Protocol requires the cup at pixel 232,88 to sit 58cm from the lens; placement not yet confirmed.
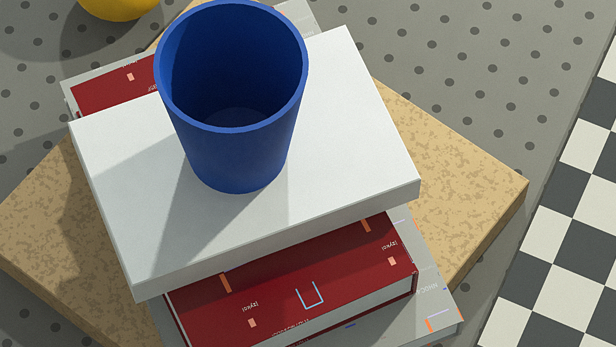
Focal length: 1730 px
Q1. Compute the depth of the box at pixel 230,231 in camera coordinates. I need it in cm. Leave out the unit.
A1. 91

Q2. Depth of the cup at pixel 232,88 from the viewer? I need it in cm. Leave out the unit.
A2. 92.4

